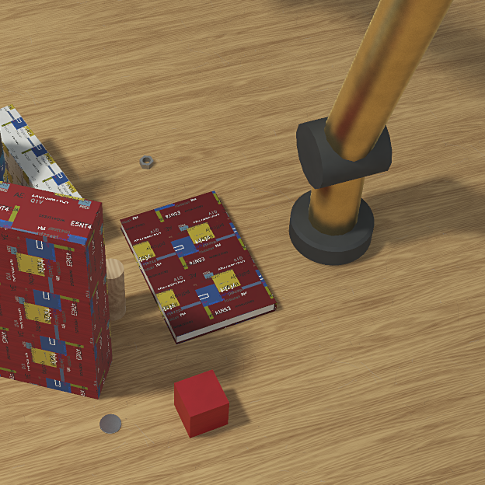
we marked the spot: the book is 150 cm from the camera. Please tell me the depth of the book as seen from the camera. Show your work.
Depth: about 150.0 cm (your figure)
There's nothing to calculate: the depth is 150.0 cm.
